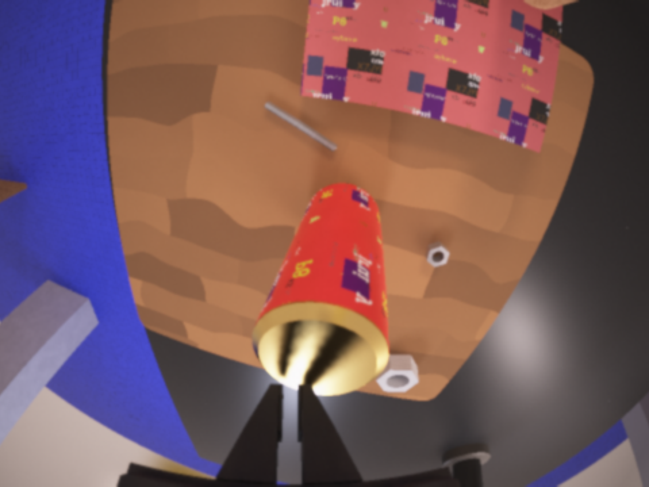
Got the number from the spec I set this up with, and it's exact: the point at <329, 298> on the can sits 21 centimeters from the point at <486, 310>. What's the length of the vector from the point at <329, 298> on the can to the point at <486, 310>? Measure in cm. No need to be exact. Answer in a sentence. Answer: A straight line from the point at <329, 298> on the can to the point at <486, 310> would be 21 centimeters long.
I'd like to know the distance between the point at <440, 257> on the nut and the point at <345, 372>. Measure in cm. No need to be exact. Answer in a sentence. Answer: The Euclidean distance from the point at <440, 257> on the nut to the point at <345, 372> measures 14 centimeters.
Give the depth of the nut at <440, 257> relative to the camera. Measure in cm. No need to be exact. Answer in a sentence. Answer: The camera is separated from the nut at <440, 257> by 22 centimeters.
